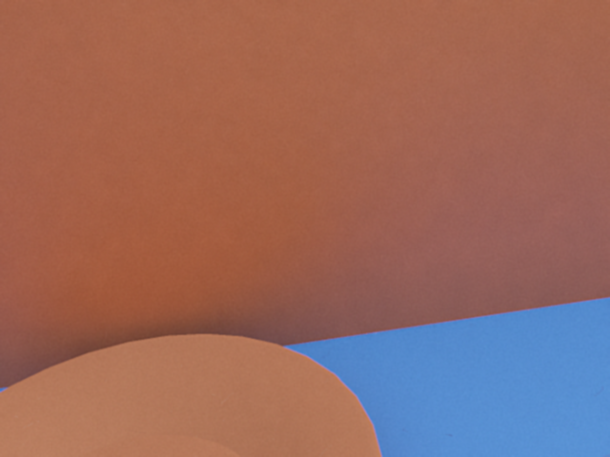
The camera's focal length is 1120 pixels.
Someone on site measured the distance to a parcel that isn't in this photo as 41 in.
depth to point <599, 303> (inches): 16.6
